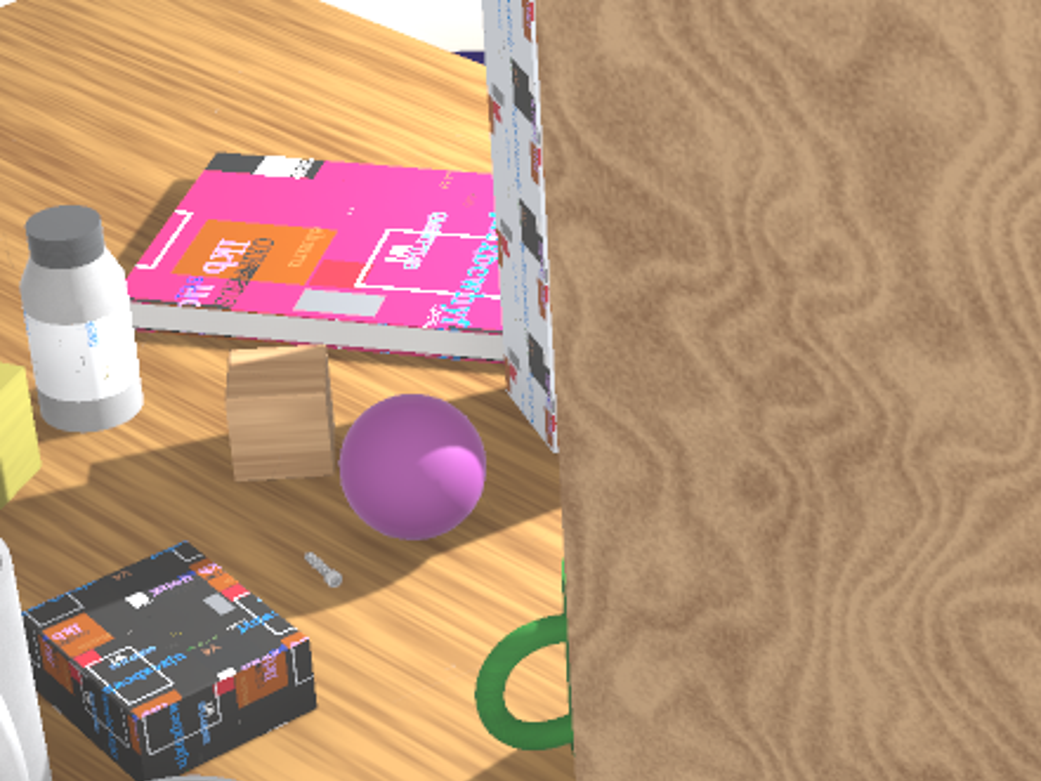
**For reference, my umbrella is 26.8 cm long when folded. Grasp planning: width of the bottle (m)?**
0.041m

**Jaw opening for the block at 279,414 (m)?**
0.041m

